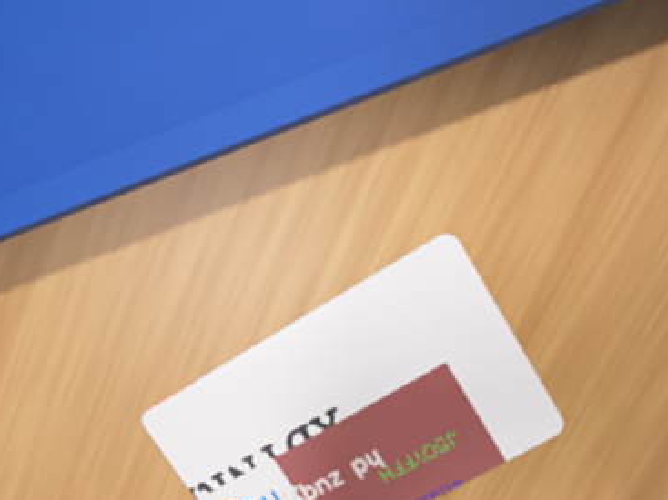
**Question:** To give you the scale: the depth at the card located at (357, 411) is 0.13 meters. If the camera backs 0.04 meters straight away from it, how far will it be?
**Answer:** That comes to 0.17 meters.

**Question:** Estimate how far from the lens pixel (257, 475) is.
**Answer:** The camera is 0.134 meters from pixel (257, 475).

